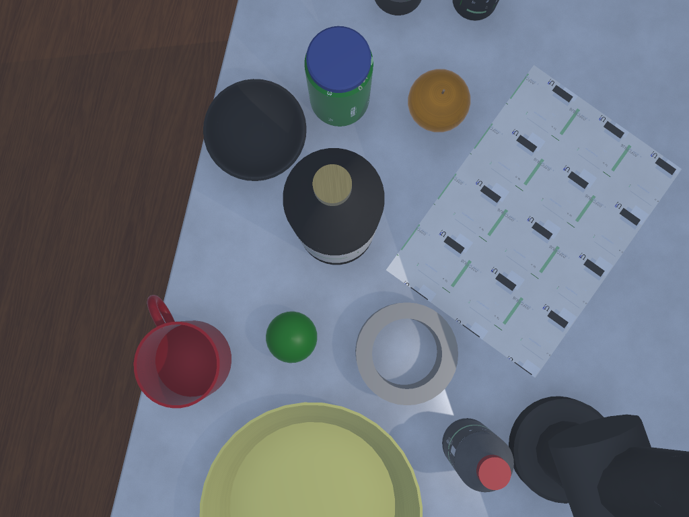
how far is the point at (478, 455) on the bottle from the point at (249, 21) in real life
21.7 inches
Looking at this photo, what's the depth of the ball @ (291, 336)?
33.1 inches
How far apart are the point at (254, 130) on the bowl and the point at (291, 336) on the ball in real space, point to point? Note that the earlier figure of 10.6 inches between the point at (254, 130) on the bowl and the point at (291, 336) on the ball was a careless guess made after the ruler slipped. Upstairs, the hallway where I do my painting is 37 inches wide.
9.7 inches
